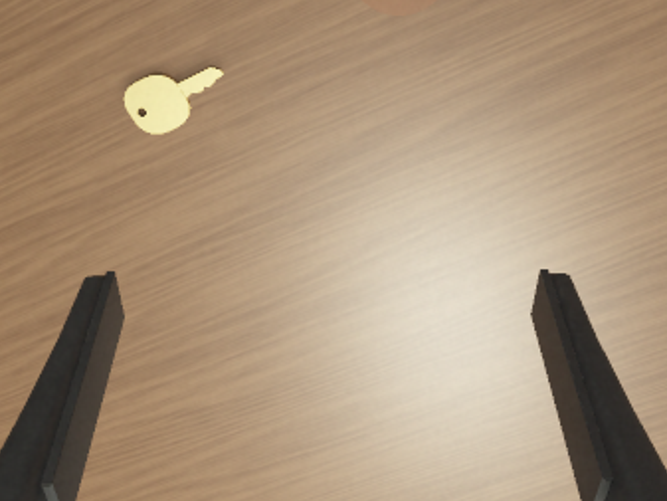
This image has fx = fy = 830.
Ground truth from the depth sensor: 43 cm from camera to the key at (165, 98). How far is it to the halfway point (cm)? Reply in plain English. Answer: That would be 21.5 cm.
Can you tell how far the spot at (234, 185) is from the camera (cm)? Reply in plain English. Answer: The spot at (234, 185) sits 46.3 cm from the camera.
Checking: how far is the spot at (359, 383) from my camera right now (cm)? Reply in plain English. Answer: The depth of the spot at (359, 383) is 54.4 cm.
